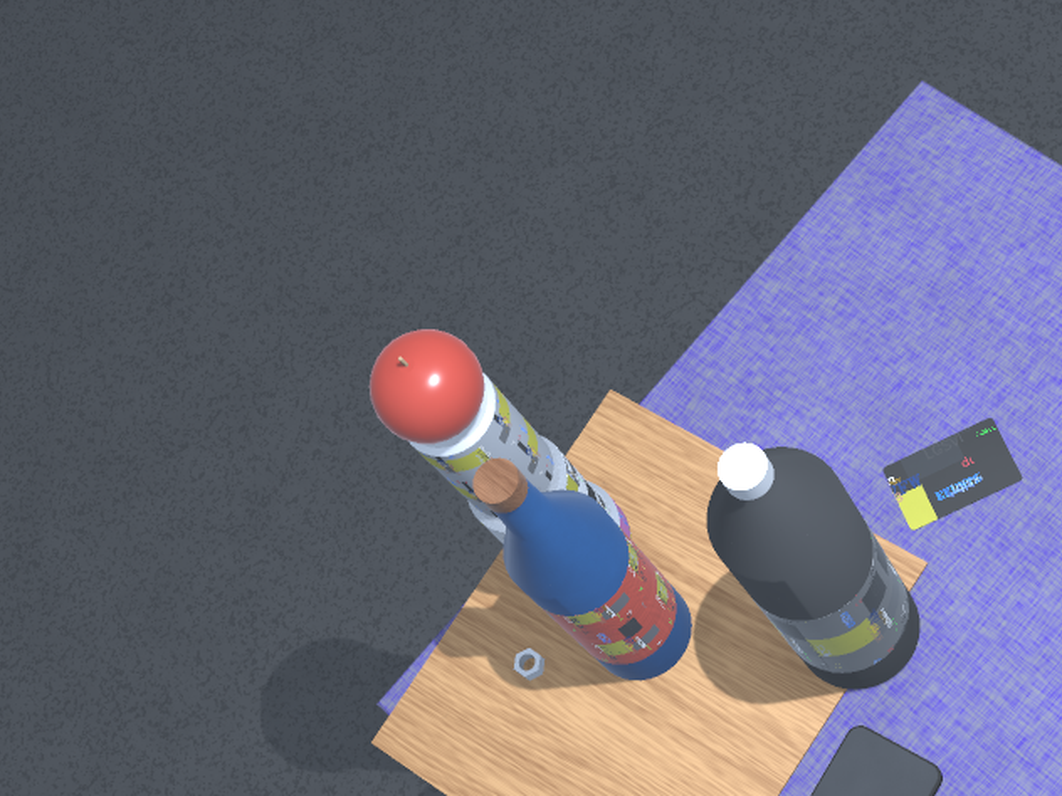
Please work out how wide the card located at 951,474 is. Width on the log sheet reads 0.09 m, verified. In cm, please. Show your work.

Actual span = 9.0 cm, as given
So the width is 9.0 cm.
